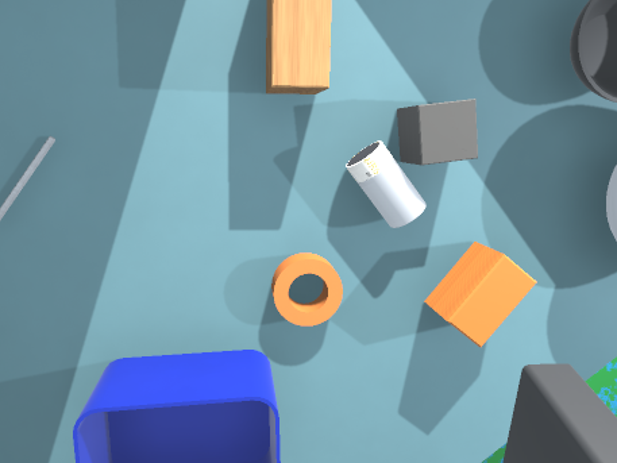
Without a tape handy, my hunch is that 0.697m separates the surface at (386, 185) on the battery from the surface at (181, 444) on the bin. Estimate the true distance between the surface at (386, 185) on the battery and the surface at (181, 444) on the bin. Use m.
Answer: 0.276
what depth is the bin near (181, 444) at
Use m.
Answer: 0.385
